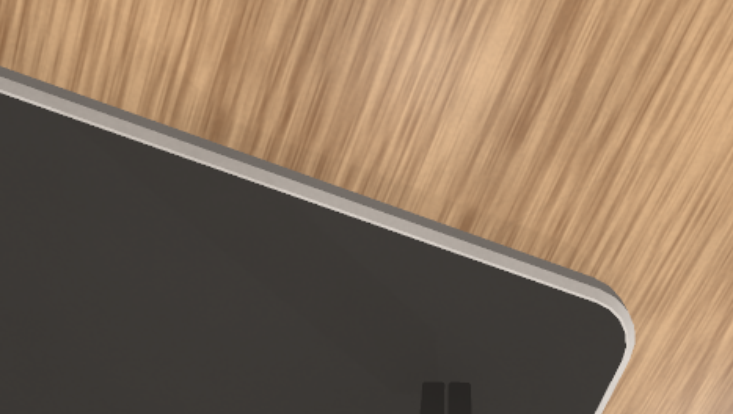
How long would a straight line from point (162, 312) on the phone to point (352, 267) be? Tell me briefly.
roughly 0.034m
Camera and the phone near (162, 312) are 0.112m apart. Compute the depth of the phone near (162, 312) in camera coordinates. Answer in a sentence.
It's 0.112m.
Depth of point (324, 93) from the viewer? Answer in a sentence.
The camera is 0.105m from point (324, 93).
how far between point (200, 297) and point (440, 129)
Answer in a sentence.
It comes to 0.05m.
